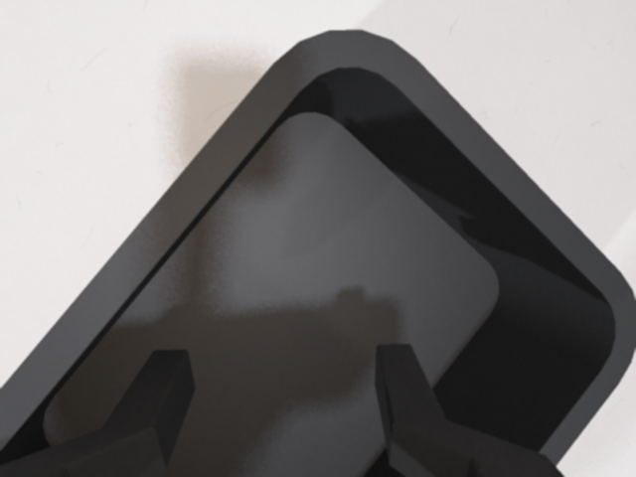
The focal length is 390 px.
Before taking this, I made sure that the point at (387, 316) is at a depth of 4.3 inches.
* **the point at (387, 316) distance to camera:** 4.3 inches.
